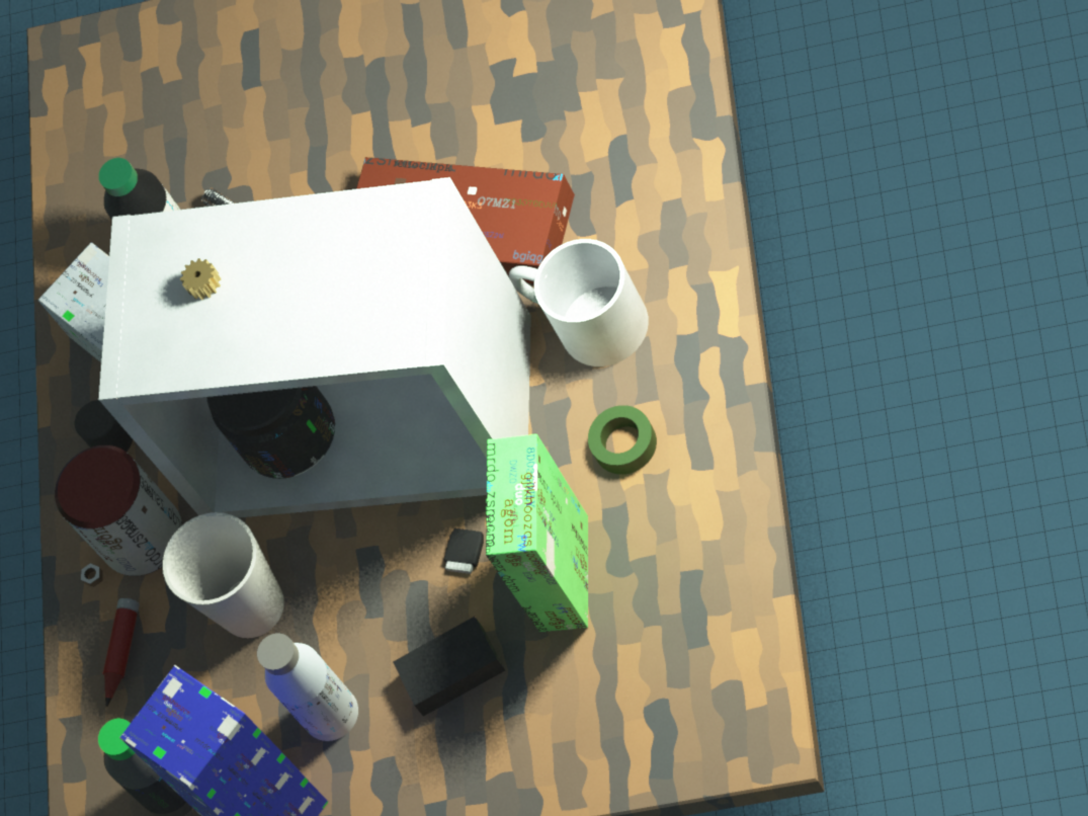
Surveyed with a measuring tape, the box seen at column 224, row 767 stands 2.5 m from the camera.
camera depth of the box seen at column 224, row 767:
2.5 m
